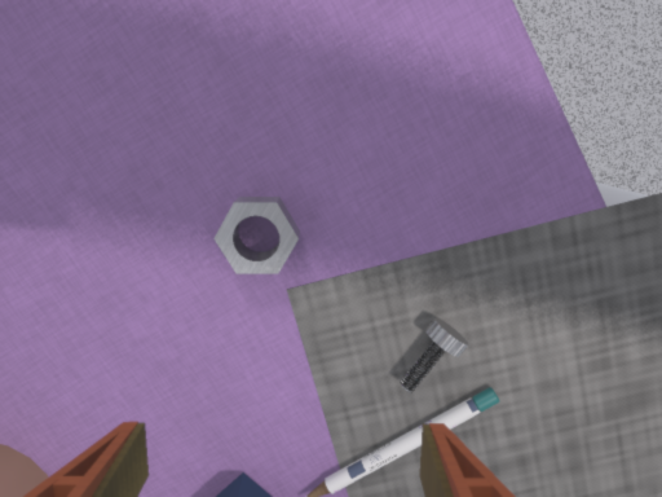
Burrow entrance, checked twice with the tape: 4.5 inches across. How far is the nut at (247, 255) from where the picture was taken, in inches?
11.5
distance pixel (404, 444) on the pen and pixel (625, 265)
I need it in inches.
6.6
